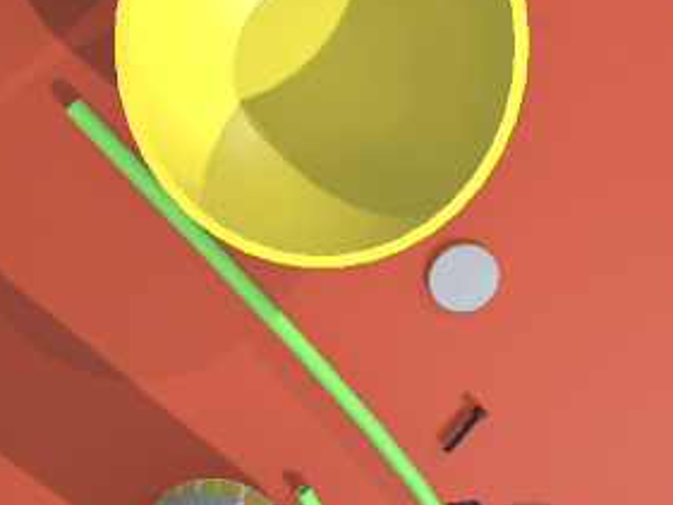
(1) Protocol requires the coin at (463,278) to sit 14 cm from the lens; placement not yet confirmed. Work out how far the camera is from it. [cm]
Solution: 20
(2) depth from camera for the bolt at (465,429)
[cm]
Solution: 21
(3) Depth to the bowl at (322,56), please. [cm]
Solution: 18.3
